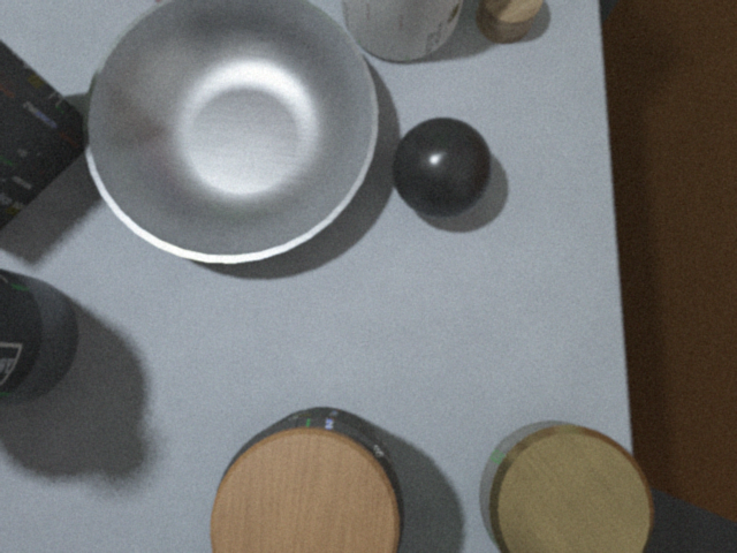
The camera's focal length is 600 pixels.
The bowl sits 37 centimetres from the camera.
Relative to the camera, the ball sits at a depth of 31 centimetres.
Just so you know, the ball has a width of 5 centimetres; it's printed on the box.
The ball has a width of 5 centimetres.
